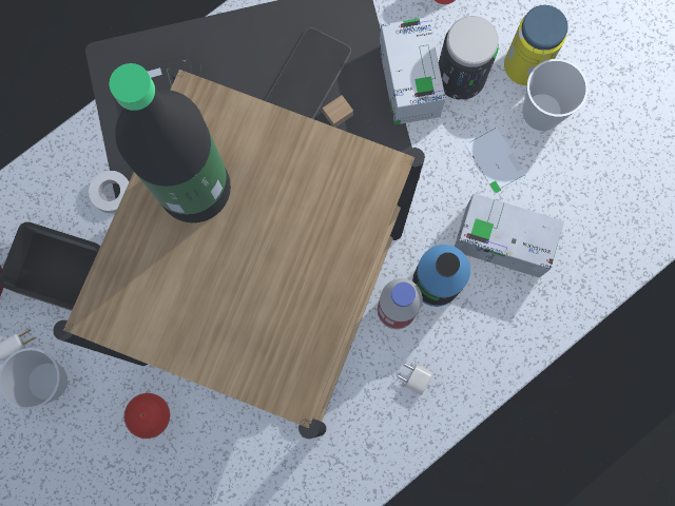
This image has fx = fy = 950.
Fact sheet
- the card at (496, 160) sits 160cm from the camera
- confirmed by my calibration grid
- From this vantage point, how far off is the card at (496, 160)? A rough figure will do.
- 160cm.
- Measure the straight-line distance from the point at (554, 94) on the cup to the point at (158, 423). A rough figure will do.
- 85cm.
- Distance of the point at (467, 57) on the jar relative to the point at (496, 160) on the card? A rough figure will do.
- 21cm.
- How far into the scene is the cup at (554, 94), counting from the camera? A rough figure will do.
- 161cm.
